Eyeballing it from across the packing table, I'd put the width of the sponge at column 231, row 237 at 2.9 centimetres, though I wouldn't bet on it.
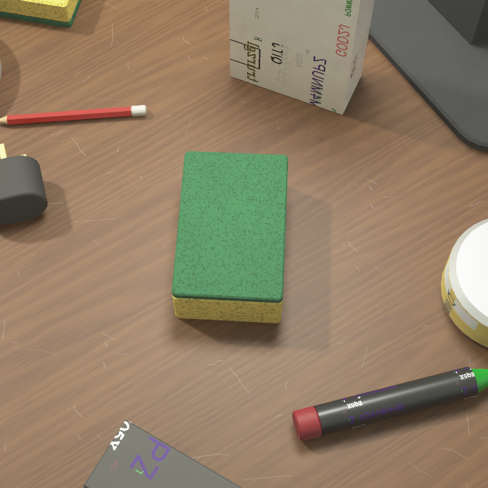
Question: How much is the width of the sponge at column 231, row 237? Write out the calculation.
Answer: Depth ≈ 62.6 cm
Endpoints: (177, 234), (285, 239)
Size in the image = sqrt((285 - 177)^2 + (239 - 234)^2) = 108 px
Focal length ≈ 970 px
True size = depth * size in the image / focal length = 62.6 * 108 / 970 = 7.0 cm
